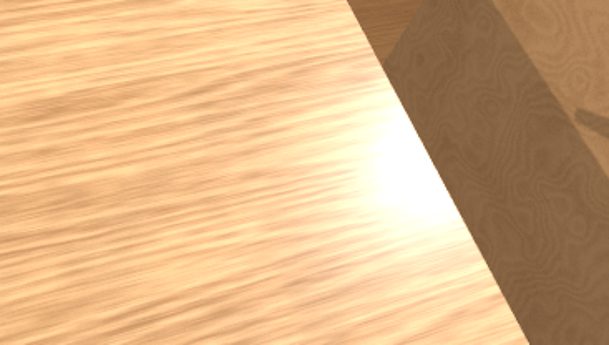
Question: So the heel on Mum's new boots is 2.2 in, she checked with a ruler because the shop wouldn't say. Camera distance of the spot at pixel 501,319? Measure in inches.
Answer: Roughly 13.4 in from the viewpoint.

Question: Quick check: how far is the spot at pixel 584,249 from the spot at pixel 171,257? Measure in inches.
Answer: Around 19.9 in.

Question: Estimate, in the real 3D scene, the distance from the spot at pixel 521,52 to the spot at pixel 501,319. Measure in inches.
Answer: Just about 16.9 in.

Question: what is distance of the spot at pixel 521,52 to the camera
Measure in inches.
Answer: Close to 28 in.

